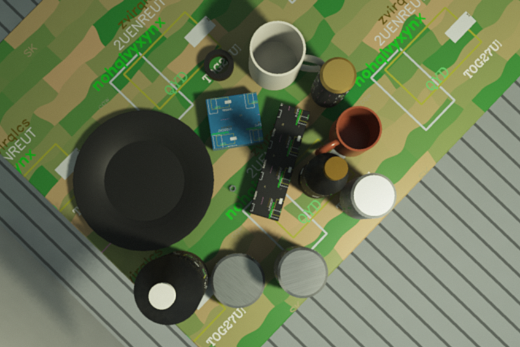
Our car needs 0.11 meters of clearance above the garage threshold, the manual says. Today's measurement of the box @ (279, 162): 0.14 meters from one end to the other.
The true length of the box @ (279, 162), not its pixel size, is 0.14 meters.
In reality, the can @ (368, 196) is 0.05 meters wide.
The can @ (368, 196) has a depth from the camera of 0.825 meters.
